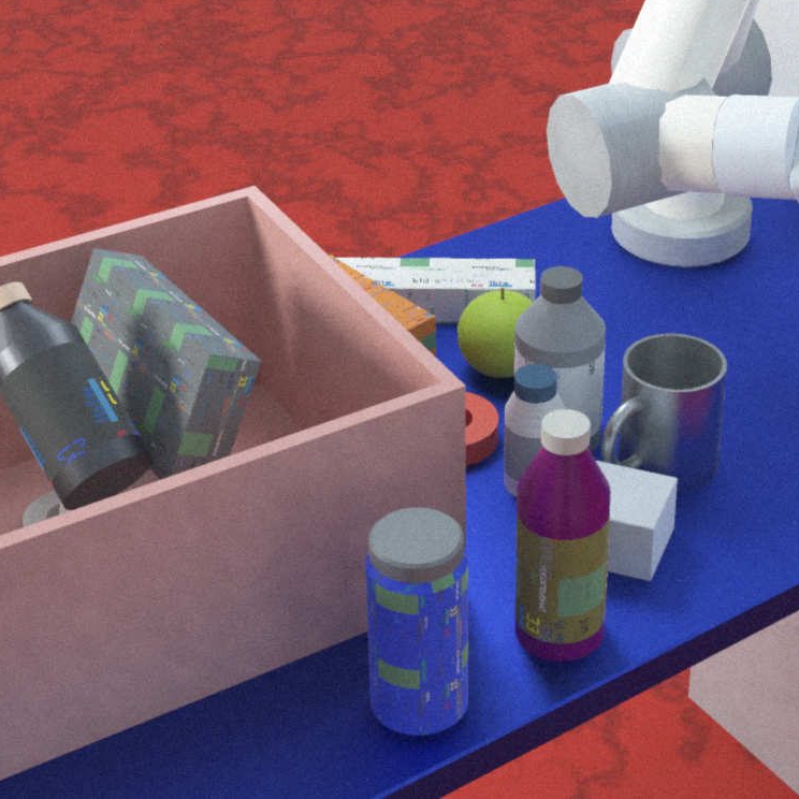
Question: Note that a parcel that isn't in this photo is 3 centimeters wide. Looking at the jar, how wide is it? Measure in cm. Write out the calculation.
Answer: Depth ≈ 120.7 cm
Edge pixels: (367, 621), (467, 621)
Span in pixels = 467 - 367 = 100 px
Focal length ≈ 2010 px
Real span = depth * span in pixels / focal length = 120.7 * 100 / 2010 = 6.0 cm
